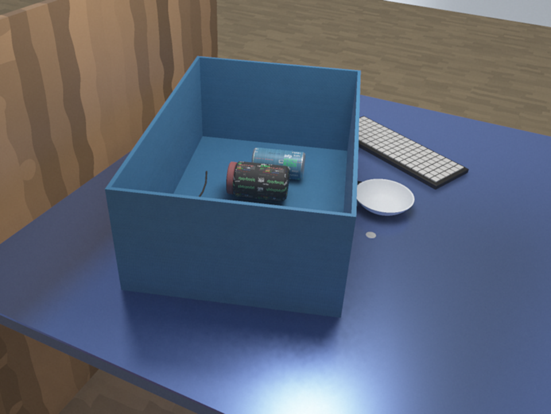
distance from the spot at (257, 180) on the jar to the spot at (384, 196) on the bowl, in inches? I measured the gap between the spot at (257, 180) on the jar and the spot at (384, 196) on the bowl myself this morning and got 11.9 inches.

11.9 inches.

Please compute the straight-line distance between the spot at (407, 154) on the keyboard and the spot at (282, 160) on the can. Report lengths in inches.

13.7 inches.

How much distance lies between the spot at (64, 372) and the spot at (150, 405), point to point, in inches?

10.6 inches.

